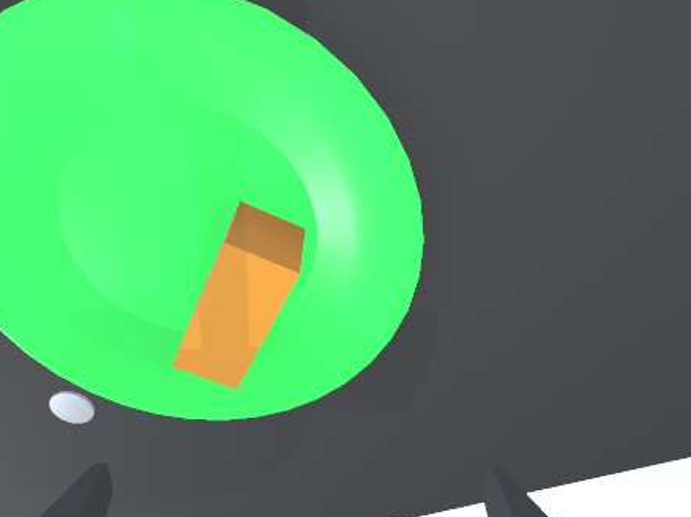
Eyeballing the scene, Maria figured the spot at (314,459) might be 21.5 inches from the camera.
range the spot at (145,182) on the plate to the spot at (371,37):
4.2 inches
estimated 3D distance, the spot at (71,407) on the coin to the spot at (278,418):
4.7 inches
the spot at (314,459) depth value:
12.6 inches
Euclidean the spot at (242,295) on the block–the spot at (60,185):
3.7 inches
